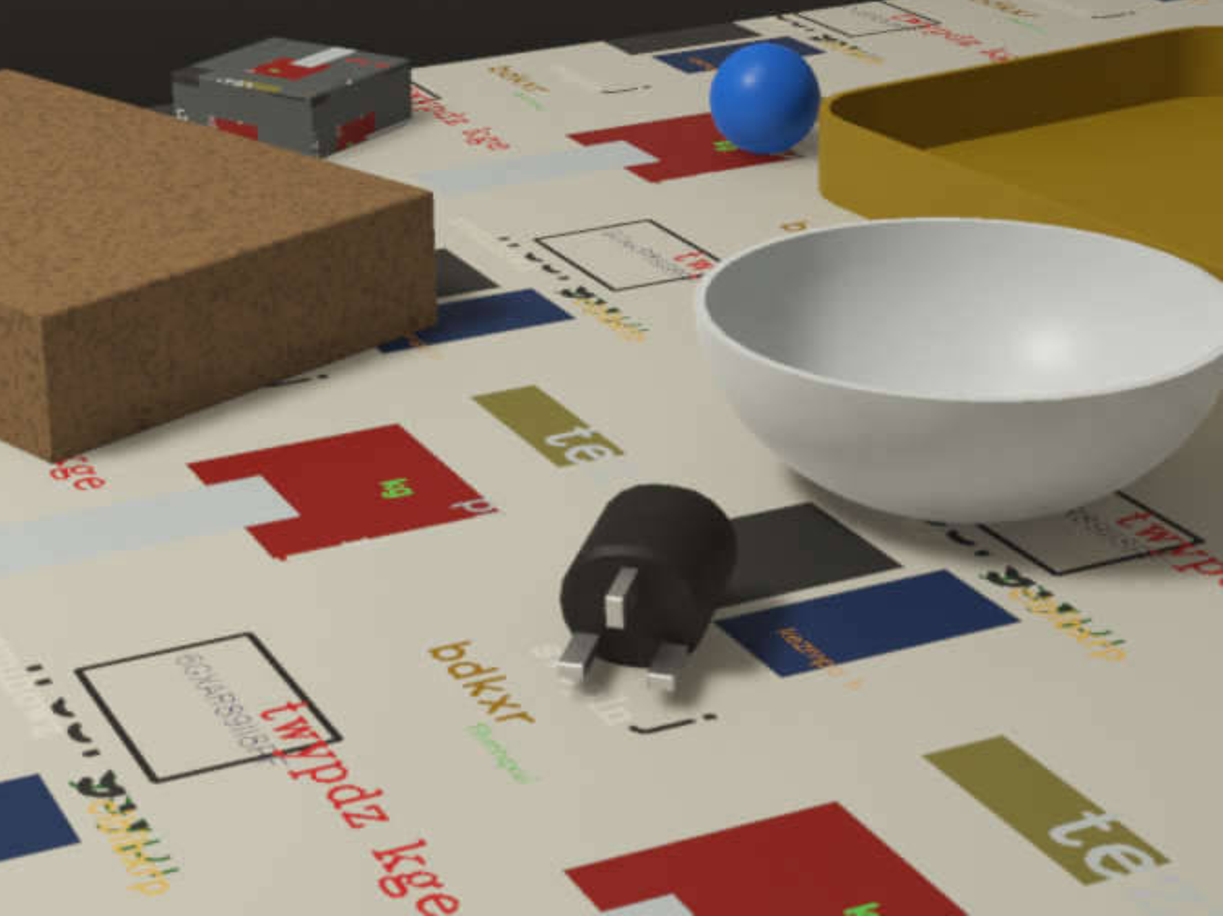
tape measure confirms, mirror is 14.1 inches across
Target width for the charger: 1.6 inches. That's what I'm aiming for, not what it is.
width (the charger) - 1.4 inches.
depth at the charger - 26.8 inches.
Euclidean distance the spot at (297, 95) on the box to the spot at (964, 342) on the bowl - 13.5 inches.
